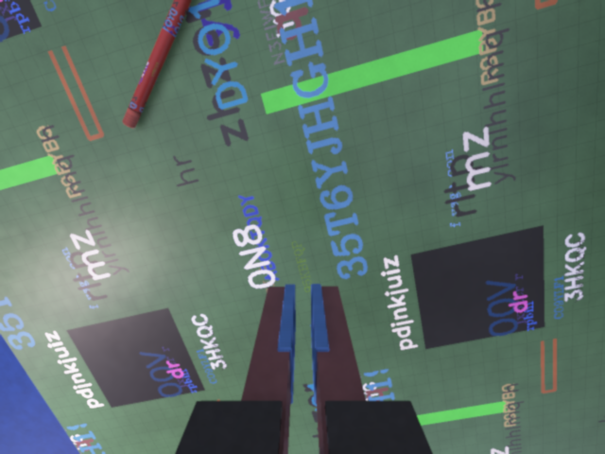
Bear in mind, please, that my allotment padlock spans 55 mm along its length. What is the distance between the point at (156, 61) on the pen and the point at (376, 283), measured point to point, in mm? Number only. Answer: 228
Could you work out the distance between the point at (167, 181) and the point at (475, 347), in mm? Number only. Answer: 298
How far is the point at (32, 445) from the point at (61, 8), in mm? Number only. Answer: 2273
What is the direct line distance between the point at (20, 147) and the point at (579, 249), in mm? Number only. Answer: 440
